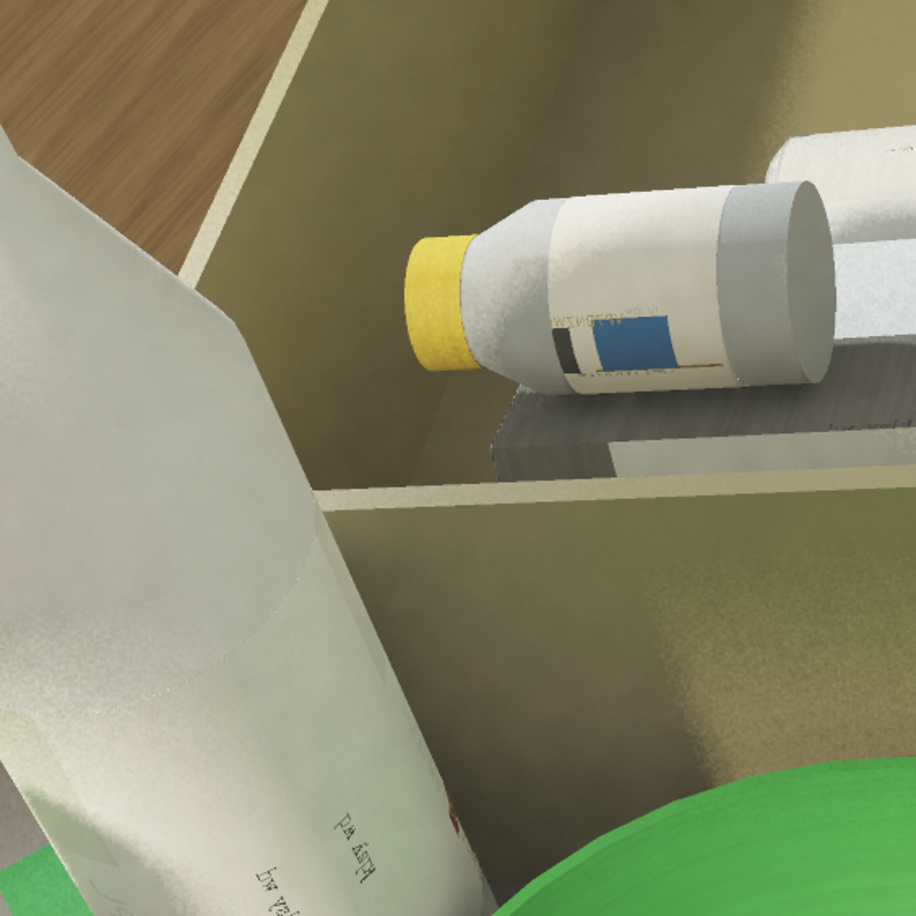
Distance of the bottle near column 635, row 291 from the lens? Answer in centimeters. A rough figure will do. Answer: 60 centimetres
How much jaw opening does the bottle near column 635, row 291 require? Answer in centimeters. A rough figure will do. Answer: 4 centimetres
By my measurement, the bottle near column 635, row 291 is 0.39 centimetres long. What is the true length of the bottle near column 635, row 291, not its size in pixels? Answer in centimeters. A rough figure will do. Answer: Roughly 9 centimetres. The 0.39 centimetres figure must have the wrong number or unit.
